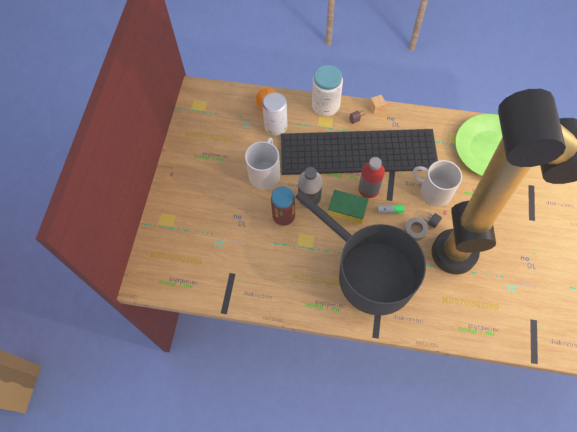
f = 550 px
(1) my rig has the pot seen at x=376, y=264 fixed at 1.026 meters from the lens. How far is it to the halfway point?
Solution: 0.513 meters.
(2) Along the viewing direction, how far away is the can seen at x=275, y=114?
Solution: 1.076 meters.
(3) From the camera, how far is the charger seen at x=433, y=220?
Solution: 1.045 meters.
